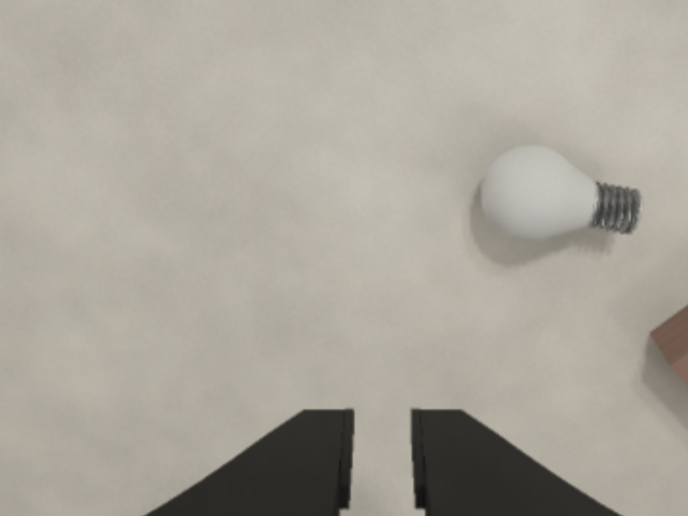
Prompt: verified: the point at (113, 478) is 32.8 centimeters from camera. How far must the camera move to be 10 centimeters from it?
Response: 22.8 centimeters

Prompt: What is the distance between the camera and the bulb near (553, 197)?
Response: 23.2 centimeters

